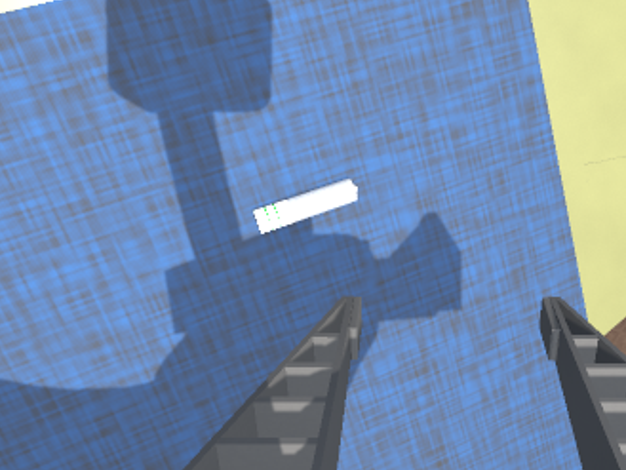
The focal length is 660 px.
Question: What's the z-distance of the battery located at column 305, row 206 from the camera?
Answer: Along the camera's viewing axis, the battery located at column 305, row 206 is 11.3 inches out.

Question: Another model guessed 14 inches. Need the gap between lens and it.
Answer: The range from the camera to the battery located at column 305, row 206 is 11.3 inches.

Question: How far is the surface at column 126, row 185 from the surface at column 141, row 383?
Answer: A straight line from the surface at column 126, row 185 to the surface at column 141, row 383 would be 3.4 inches long.

